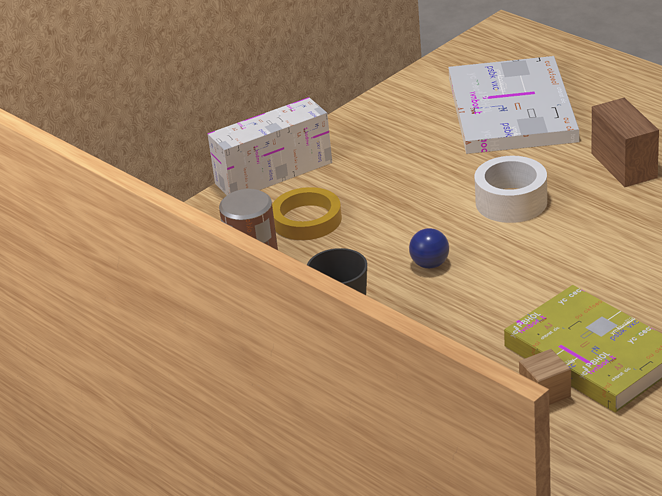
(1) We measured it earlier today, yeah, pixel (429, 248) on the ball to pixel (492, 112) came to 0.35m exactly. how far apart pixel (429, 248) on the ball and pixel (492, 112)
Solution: 0.35m.
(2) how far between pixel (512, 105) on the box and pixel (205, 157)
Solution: 0.48m.
